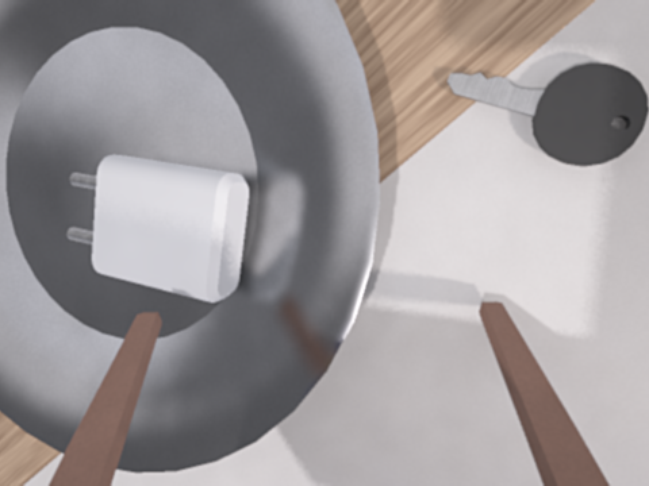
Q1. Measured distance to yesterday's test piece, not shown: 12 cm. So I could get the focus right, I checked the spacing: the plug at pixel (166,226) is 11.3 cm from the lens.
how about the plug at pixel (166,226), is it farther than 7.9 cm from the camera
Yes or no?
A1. yes

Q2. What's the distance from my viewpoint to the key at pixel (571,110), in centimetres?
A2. 9.7 cm

